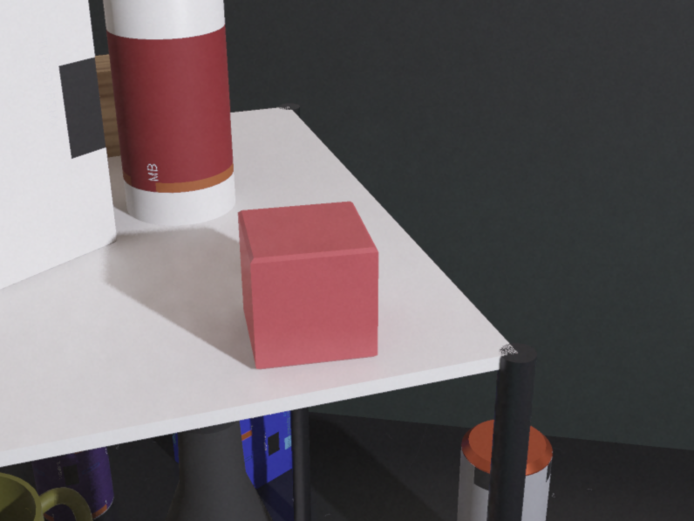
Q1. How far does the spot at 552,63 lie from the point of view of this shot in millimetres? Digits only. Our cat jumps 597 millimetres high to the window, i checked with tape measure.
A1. 990

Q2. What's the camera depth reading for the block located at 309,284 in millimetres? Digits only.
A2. 307

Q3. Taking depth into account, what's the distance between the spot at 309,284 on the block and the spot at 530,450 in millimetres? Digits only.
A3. 306

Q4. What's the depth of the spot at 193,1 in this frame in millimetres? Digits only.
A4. 383

